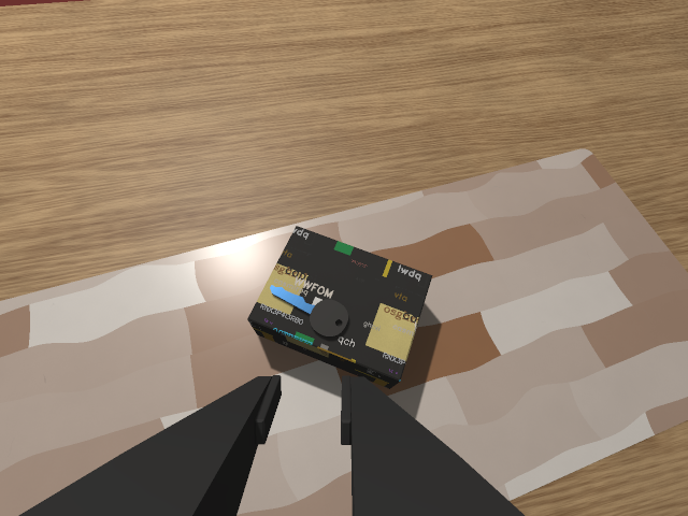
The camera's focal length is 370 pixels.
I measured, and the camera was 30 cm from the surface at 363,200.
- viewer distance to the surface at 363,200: 30 cm.
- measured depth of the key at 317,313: 21.4 cm.
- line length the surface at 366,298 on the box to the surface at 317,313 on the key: 3.1 cm.
